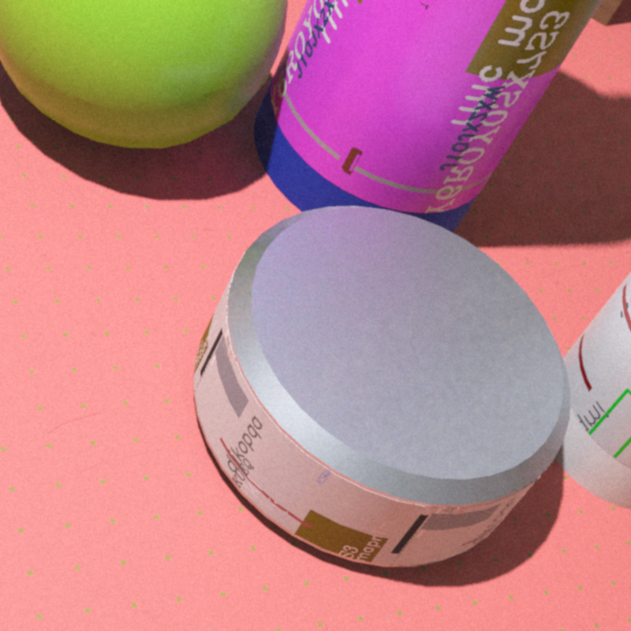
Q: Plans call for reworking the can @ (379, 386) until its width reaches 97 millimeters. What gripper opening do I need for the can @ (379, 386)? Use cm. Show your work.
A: Depth ≈ 32.2 cm
Edge pixels: (218, 303), (542, 473)
Apparent size = √((542 − 218)² + (473 − 303)²) = 366 px
Focal length ≈ 1440 px
Actual size = depth × apparent size / focal length = 32.2 × 366 / 1440 = 8.2 cm
